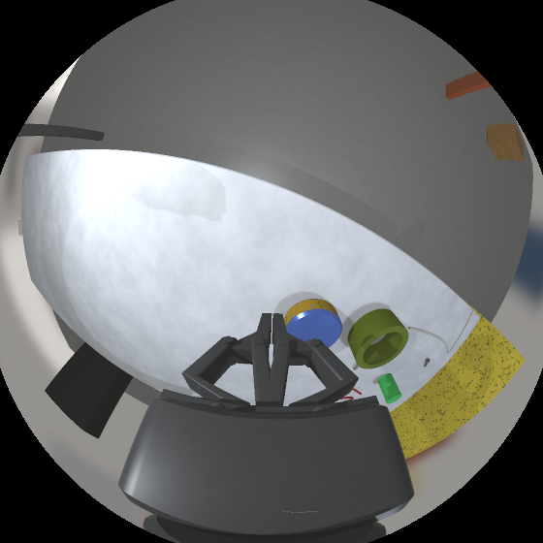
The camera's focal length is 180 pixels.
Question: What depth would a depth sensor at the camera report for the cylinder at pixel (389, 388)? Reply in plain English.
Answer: 11.7 inches.

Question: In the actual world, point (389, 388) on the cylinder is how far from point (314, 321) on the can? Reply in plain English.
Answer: Just about 12.5 inches.

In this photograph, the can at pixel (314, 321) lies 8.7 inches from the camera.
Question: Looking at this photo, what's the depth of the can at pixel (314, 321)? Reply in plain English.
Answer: 8.7 inches, going by the figure you gave.

